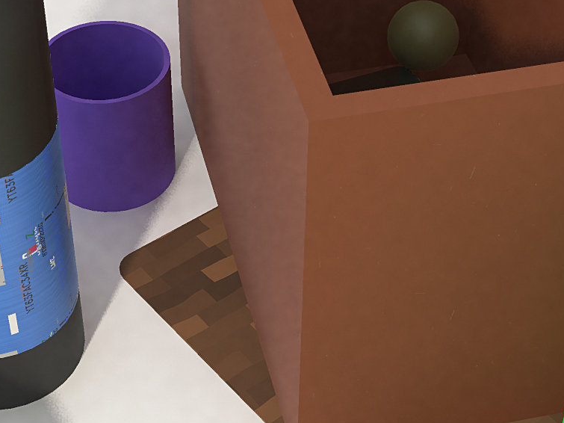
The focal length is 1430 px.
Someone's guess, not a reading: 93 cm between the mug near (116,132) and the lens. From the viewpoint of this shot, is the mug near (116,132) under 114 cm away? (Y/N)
Y.
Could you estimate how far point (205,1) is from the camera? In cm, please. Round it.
76
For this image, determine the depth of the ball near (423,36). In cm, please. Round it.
84
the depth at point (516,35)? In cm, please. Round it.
84
